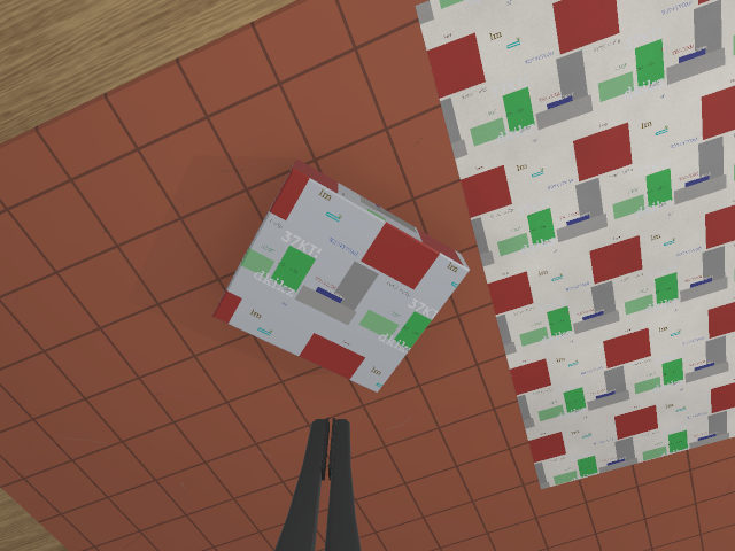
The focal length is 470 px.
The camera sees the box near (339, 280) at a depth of 9 inches.
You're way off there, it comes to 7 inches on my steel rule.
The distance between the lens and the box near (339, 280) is 7 inches.
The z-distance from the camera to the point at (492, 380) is 9 inches.
